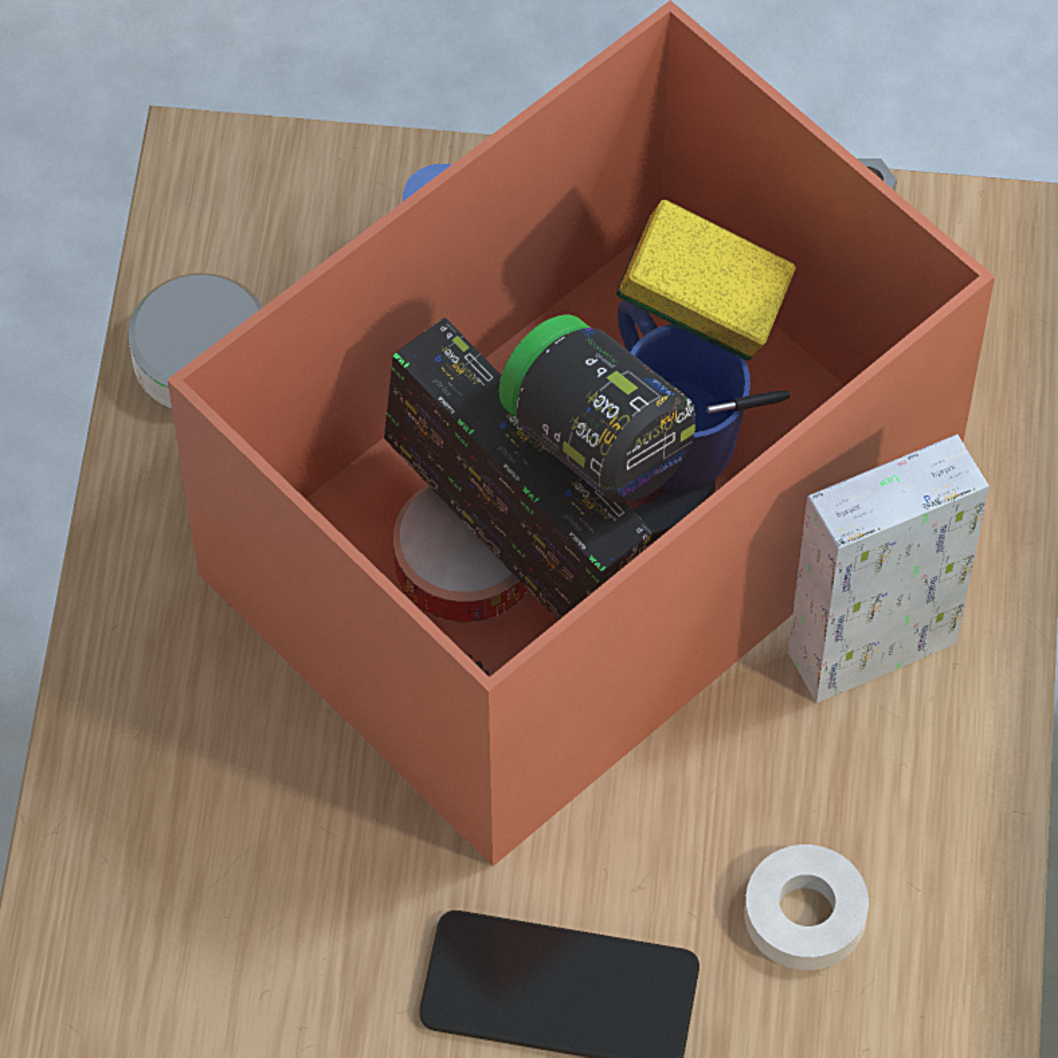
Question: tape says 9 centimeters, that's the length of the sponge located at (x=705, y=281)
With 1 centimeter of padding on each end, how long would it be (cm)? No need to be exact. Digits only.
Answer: 11

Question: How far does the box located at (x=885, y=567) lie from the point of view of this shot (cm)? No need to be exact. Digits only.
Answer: 213

